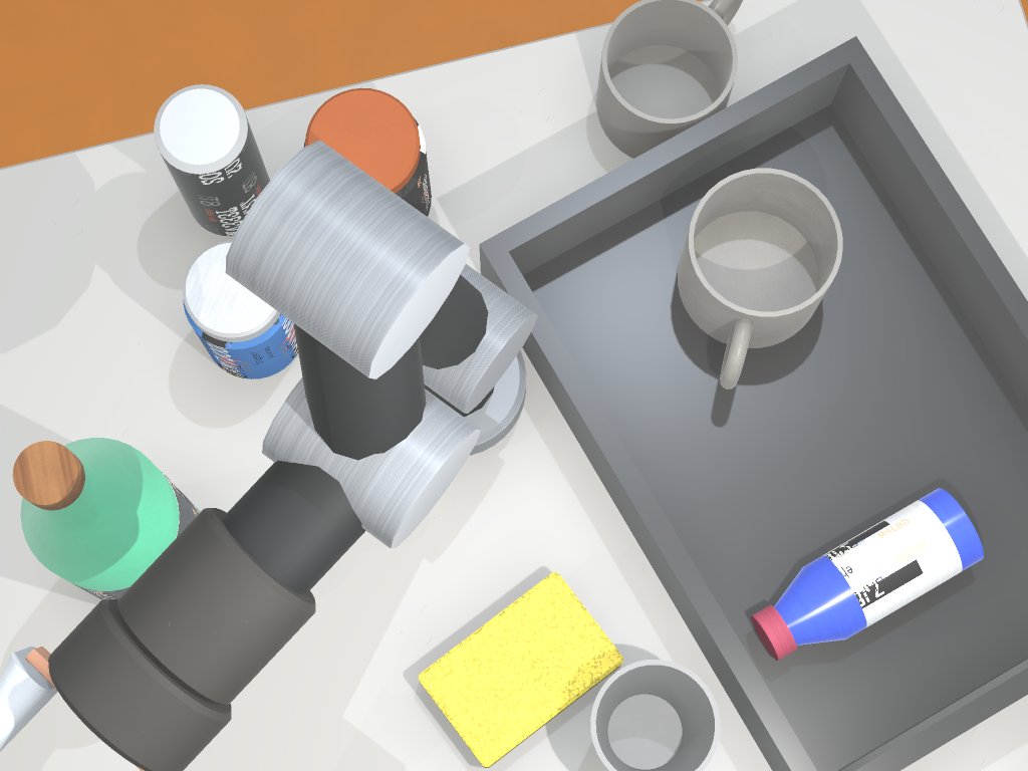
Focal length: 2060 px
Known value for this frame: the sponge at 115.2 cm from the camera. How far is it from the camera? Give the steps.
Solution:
Depth = 115.2 cm (as stated)
Answer: 115.2 cm
